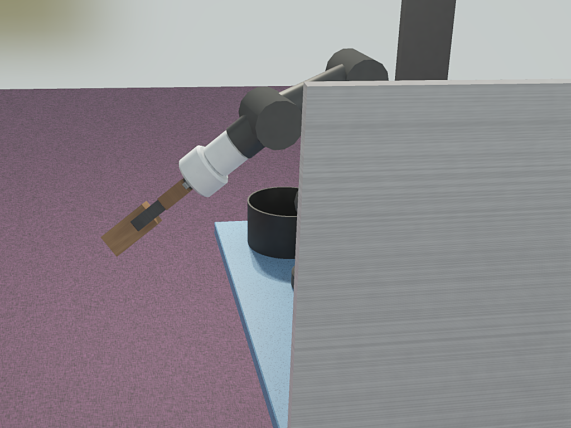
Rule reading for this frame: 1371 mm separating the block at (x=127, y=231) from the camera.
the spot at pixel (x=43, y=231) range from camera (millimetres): 3503
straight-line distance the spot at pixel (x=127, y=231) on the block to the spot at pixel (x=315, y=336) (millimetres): 469
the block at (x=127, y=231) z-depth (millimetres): 1371
